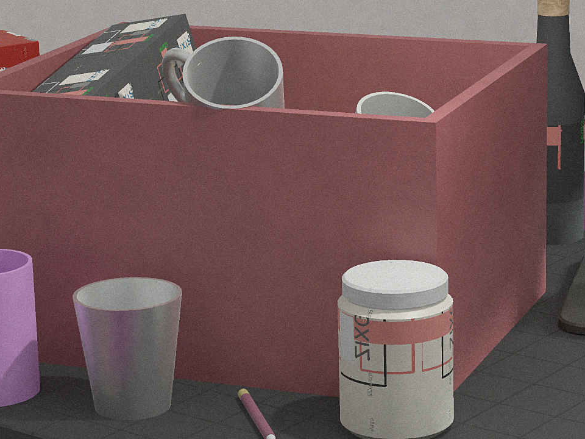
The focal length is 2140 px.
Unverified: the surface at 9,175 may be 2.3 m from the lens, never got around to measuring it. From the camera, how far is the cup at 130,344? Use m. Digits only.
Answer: 1.57
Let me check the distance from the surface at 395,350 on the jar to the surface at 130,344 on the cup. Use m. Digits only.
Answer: 0.2
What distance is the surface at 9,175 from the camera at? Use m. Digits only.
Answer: 1.69
